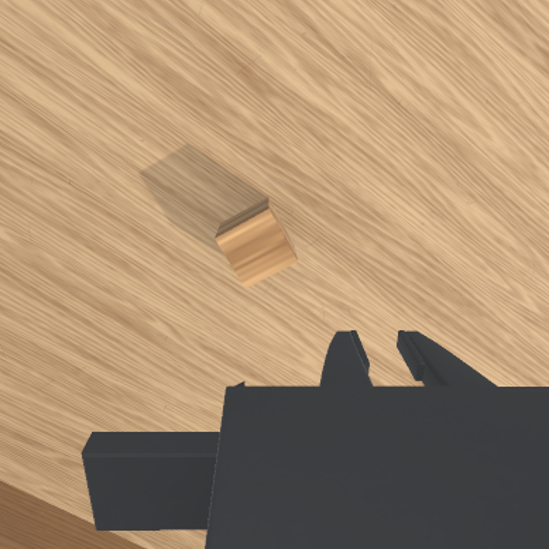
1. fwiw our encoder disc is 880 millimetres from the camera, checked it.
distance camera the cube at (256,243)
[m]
0.24m
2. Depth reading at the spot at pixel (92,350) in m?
0.299m
